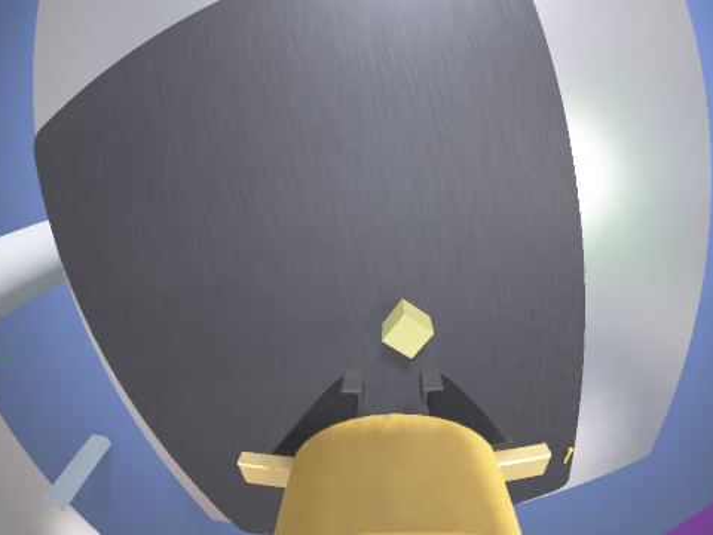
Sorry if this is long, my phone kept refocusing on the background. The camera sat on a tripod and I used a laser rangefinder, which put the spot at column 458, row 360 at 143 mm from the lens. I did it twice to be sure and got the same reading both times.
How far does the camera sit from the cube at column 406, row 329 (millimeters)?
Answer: ~124 mm
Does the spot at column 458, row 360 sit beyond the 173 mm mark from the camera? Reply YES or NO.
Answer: NO
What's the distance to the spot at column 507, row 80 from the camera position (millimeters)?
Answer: ~104 mm
